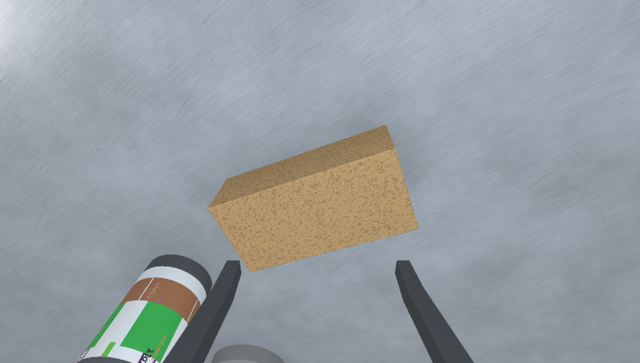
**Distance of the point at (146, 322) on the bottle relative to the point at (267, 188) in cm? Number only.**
14

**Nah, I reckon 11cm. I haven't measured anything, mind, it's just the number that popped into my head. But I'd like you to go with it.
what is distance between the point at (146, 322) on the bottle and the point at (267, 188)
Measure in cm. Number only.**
14

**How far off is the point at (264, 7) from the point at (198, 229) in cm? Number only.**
18

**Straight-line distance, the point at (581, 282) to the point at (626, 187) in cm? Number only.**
10

